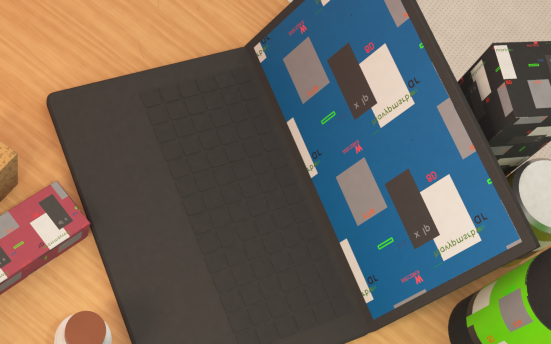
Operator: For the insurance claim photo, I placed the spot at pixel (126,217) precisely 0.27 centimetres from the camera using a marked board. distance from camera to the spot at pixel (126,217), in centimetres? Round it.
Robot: That 0.27 centimetres doesn't fit this picture. I'd estimate 81 centimetres.
